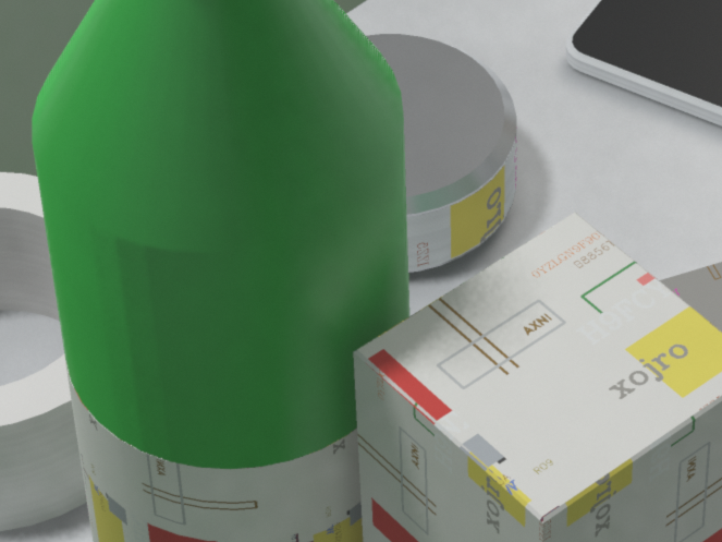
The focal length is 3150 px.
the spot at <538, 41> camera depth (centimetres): 110
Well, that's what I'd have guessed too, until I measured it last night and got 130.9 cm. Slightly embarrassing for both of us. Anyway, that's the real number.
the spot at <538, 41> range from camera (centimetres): 130.9
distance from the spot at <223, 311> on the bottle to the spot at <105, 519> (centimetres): 12.9
